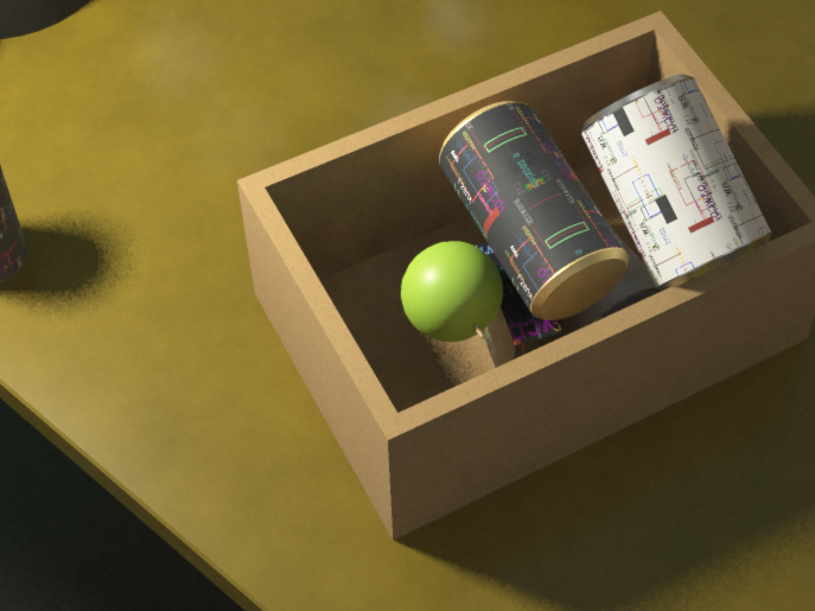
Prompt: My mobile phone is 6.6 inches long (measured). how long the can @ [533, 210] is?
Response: 5.2 inches

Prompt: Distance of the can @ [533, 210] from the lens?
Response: 39 inches

